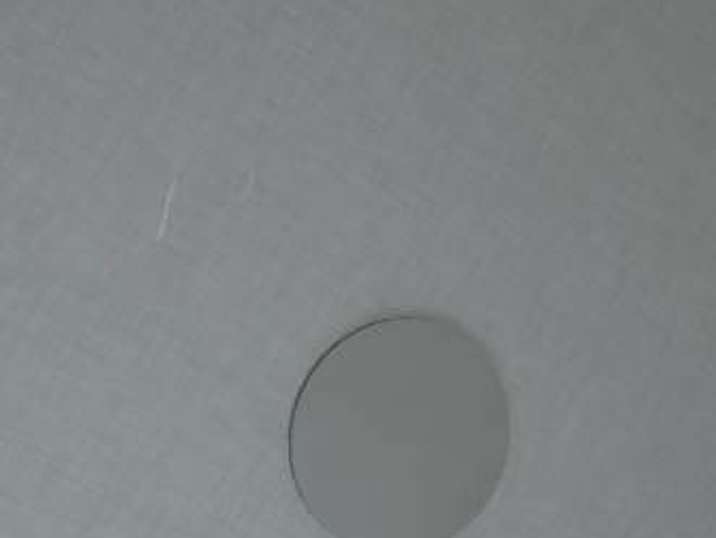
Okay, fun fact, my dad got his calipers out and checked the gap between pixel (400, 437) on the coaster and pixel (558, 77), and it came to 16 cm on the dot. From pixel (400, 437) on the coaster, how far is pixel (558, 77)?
It comes to 16 cm.
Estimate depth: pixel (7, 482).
33.5 cm from the camera.
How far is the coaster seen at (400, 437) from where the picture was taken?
39 cm from the camera.
